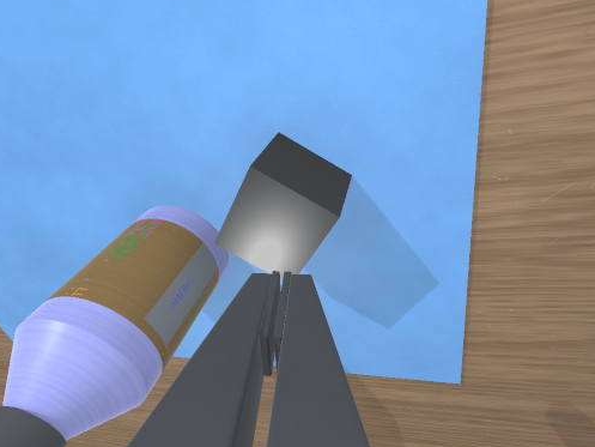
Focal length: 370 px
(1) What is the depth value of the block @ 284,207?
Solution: 15.8 centimetres.
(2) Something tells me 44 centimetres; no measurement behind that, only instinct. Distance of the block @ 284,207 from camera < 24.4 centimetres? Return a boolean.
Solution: True
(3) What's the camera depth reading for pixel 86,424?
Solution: 15.9 centimetres.
